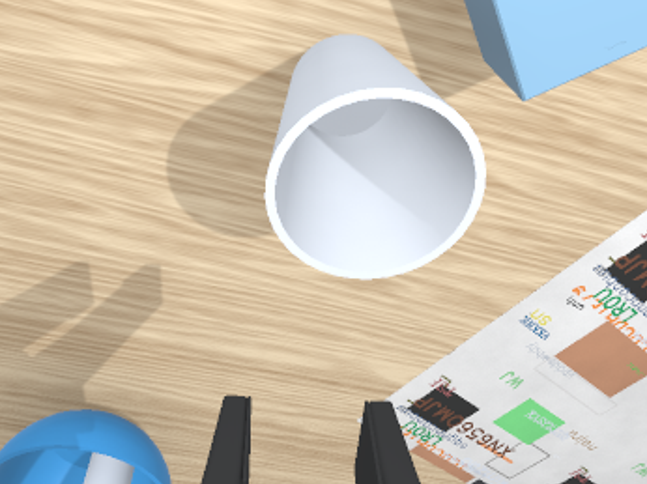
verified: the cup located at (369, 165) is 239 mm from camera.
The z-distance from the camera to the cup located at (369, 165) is 239 mm.
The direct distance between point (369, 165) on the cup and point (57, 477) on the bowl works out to 299 mm.
